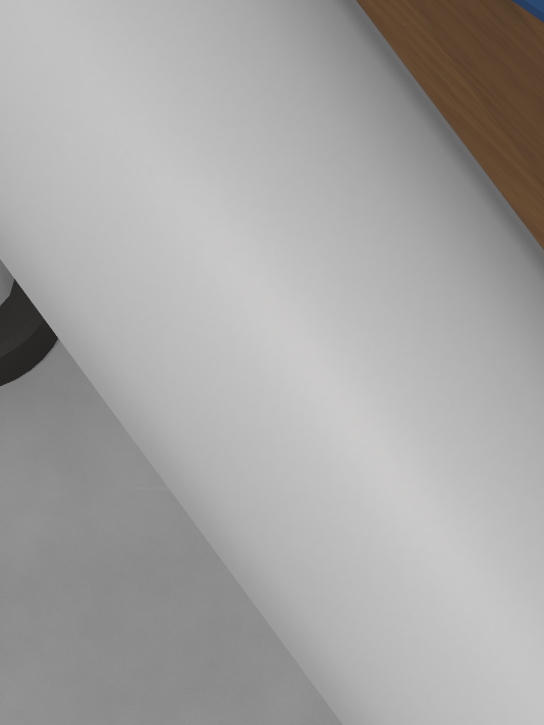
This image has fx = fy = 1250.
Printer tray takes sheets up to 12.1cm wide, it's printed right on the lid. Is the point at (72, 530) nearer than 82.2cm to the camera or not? Yes.
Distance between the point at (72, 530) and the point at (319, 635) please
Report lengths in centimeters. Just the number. 45.5
